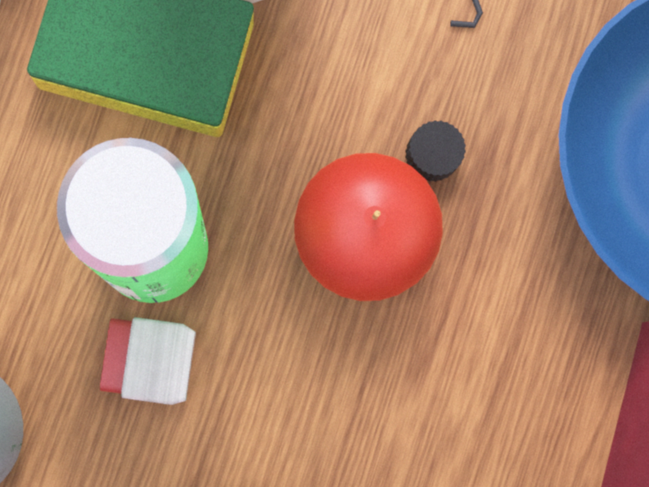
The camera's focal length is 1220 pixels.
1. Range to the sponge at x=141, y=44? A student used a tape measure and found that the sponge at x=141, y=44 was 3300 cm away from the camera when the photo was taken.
I think there's been a mix-up: it looks like 56.5 cm, not 3300 cm.
